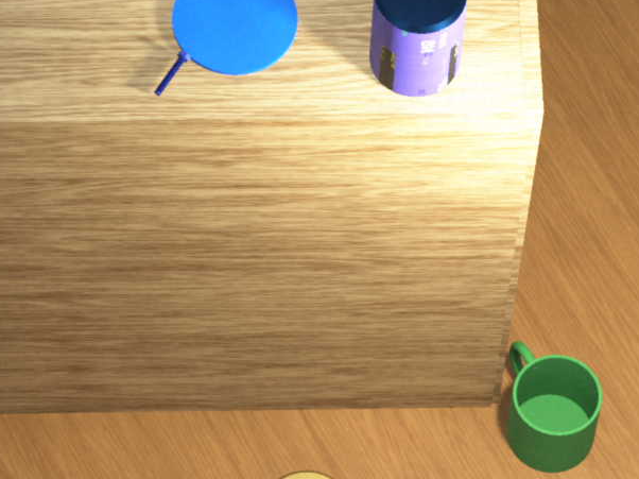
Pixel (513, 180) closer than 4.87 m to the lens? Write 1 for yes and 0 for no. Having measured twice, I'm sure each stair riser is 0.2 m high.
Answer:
1
